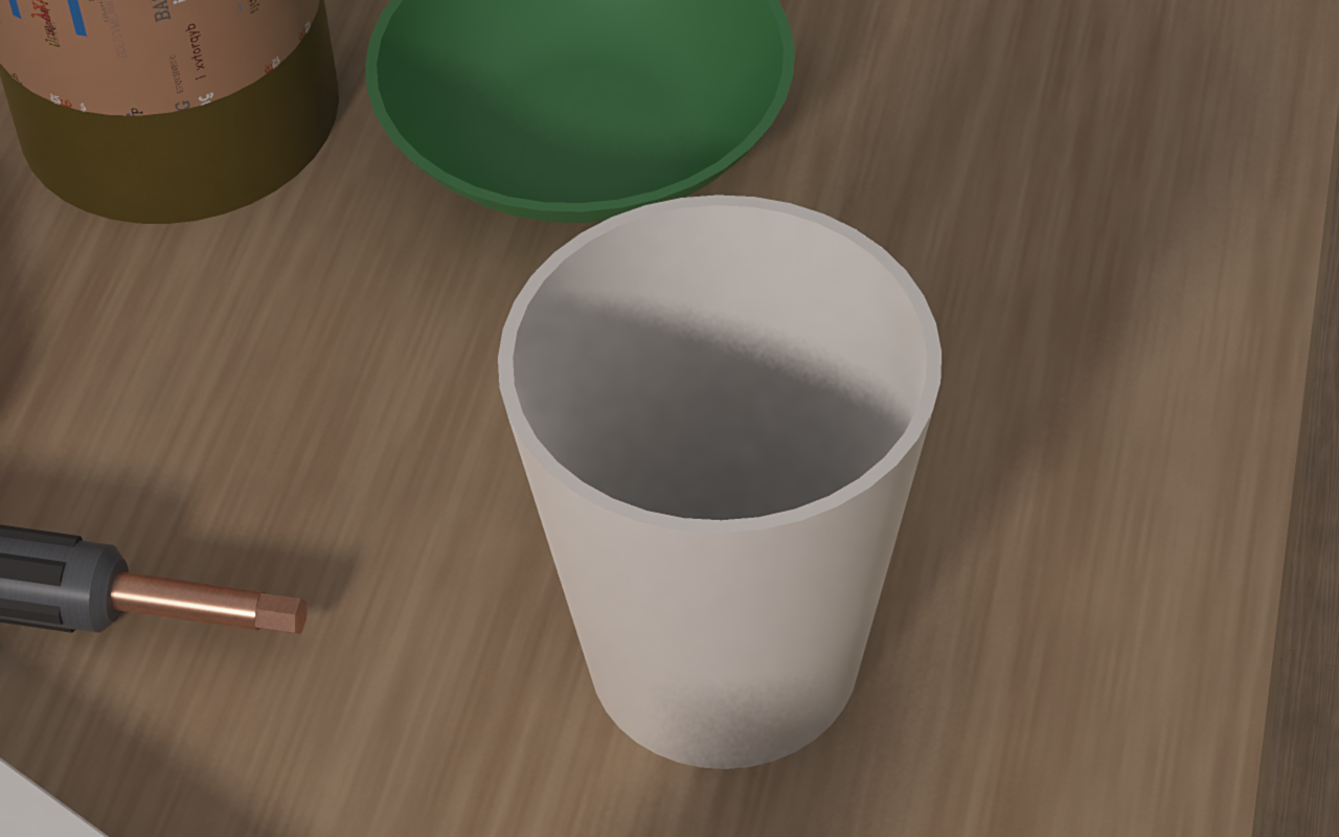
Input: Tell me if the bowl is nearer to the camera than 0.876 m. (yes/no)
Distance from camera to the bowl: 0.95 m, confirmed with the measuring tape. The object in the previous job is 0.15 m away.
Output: No
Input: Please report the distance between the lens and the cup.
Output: 0.789 m
